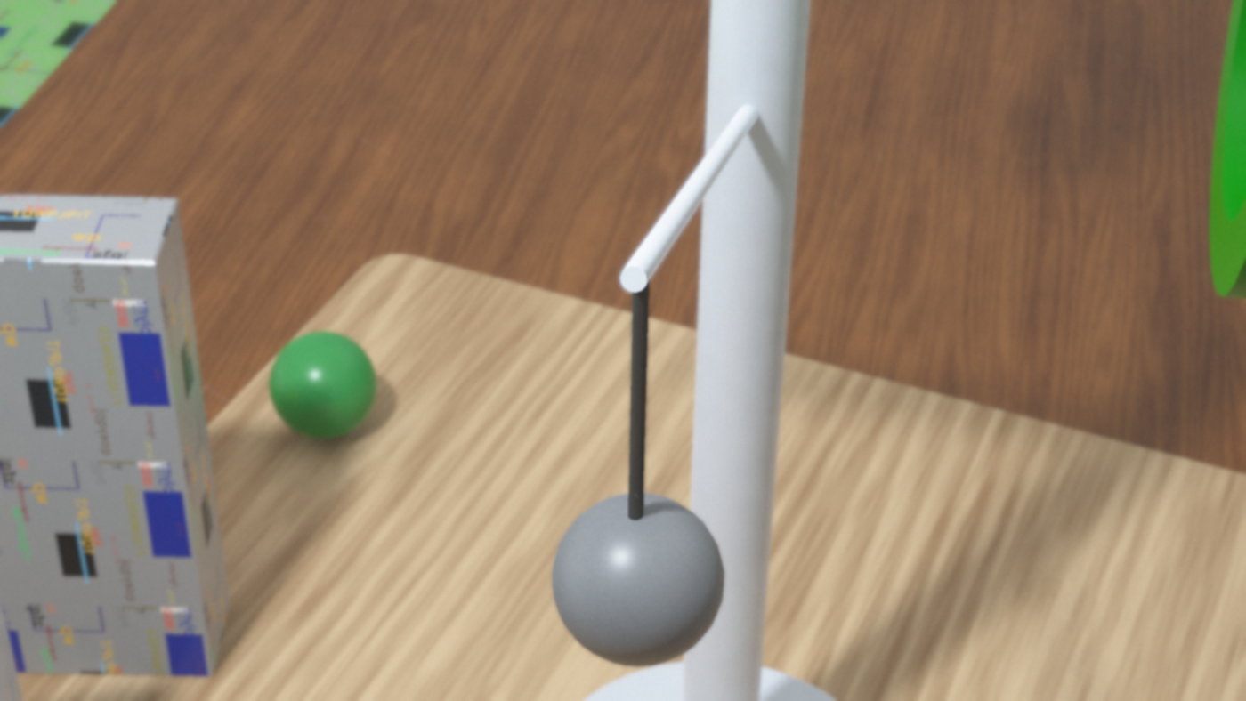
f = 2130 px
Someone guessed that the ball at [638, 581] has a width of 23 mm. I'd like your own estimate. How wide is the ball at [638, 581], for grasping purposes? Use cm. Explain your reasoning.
Distance ≈ 44.2 cm
Edge pixels: (552, 580), (724, 580)
Span in the image = 724 − 552 = 172 px
Physical span = distance × span in the image / focal length = 44.2 × 172 / 2130 = 3.6 cm
